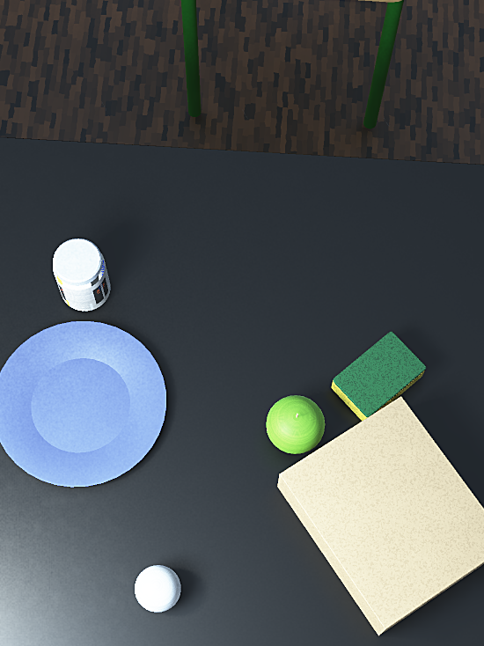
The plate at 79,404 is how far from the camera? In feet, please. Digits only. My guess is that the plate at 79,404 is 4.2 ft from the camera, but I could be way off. 4.9
